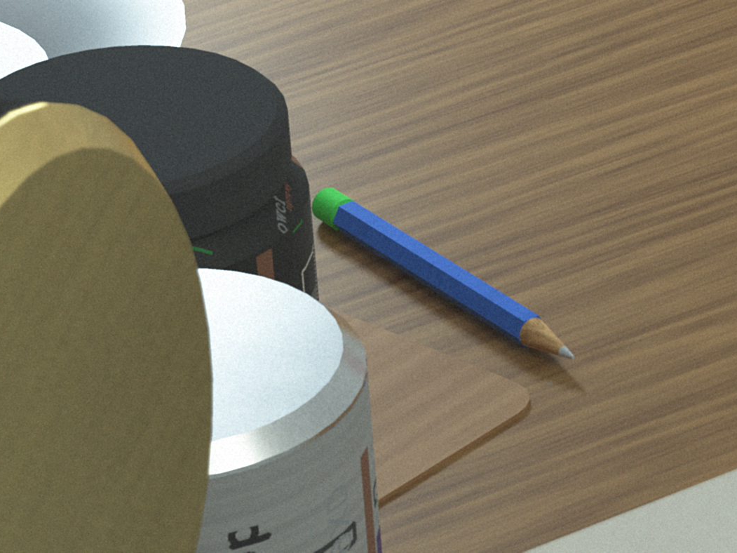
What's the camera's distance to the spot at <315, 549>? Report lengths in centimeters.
Approximately 77.9 centimetres.
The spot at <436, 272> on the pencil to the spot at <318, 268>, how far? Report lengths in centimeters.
Approximately 3.5 centimetres.
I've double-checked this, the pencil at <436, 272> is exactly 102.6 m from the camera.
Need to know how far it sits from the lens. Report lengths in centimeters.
About 102.6 centimetres, going by the photo. Is 102.6 m a typo?
